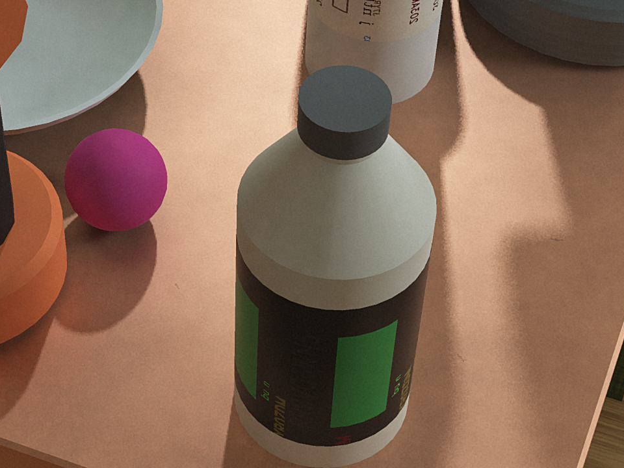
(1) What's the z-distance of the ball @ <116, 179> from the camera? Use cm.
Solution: About 69.3 cm from the camera.
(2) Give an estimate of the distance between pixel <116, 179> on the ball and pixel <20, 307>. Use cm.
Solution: About 6.5 cm.
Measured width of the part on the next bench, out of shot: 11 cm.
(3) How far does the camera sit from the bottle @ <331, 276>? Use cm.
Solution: About 56.5 cm from the camera.
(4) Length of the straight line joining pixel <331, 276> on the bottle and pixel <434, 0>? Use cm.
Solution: Looks like 21.9 cm.
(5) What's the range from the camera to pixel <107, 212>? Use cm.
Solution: That's 69.8 cm.
